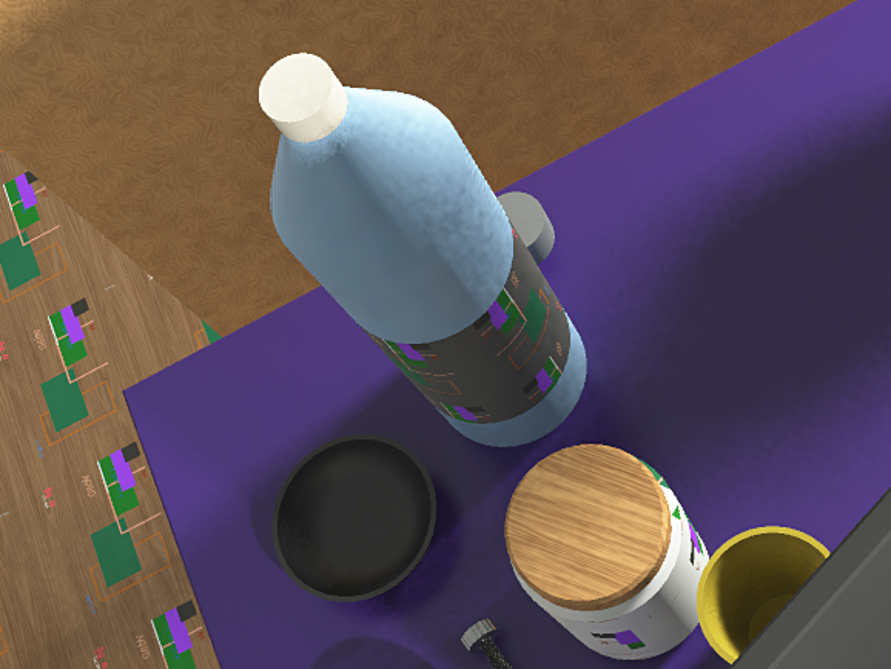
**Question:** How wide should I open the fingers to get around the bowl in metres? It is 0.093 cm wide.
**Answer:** 0.093 cm can't be right. It looks like about 0.093m.

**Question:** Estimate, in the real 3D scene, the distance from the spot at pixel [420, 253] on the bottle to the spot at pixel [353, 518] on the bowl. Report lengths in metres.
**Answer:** 0.258m

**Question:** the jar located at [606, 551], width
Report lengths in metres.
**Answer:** 0.077m

